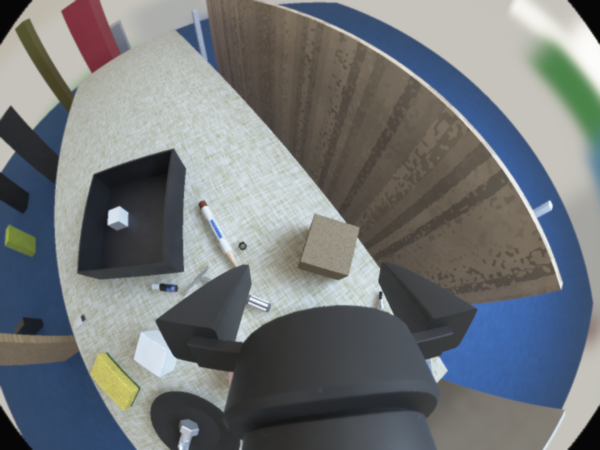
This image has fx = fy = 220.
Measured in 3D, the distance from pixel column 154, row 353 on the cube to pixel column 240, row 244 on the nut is 23.5 cm.
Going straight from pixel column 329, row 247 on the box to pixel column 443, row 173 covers 30.3 cm.
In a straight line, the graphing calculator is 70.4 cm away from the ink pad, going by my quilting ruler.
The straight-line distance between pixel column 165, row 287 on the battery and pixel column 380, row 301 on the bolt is 36.8 cm.
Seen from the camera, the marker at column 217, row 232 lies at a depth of 35.2 cm.
